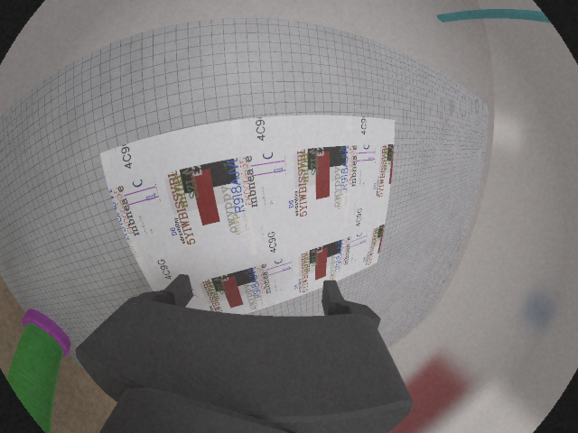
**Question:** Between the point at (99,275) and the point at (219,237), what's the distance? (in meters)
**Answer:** ~0.138 metres.

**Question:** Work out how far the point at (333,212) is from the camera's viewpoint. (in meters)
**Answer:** ~0.215 metres.

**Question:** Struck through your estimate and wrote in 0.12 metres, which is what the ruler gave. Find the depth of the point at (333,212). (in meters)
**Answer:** 0.12 metres.

